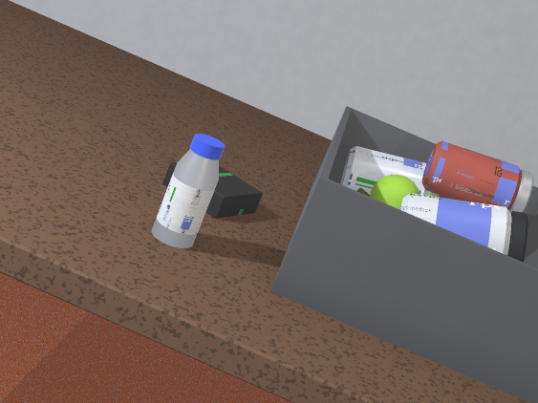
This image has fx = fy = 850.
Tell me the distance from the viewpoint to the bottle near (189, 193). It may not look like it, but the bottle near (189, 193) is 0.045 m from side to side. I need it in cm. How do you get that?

Physical span ≈ 4.5 cm (given)
Edges: (169, 182), (210, 198)
Apparent span = √((210 - 169)² + (198 - 182)²) = 44 px
Distance from the camera = focal length · physical span / apparent span = 850 · 4.5 / 44 = 86.9 cm
